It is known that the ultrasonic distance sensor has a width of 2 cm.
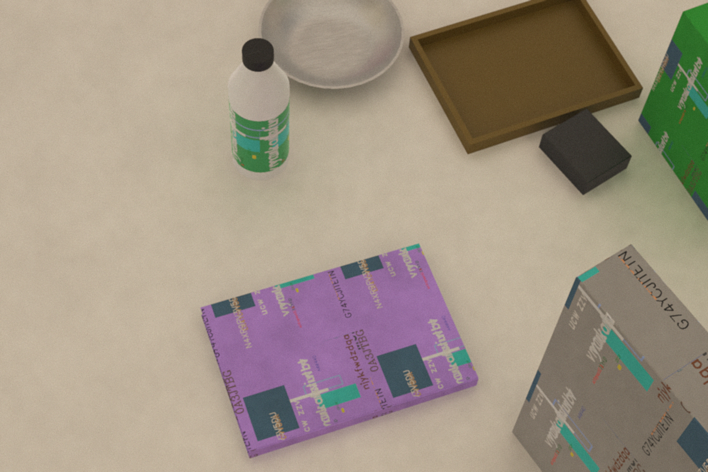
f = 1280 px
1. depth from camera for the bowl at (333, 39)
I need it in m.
approx. 1.43 m
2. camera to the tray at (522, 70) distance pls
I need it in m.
approx. 1.42 m
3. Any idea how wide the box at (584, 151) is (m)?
approx. 0.08 m
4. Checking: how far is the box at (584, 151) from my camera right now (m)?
approx. 1.35 m
